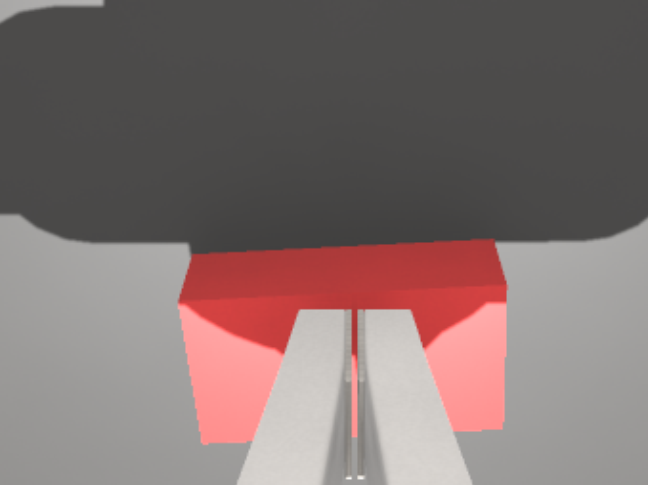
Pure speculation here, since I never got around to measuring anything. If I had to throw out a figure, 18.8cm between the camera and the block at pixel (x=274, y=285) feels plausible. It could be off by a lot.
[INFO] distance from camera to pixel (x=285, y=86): 17.3cm
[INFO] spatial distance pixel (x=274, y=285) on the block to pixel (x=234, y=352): 1.5cm
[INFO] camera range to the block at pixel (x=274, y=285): 17.7cm
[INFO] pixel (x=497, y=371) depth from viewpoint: 18cm
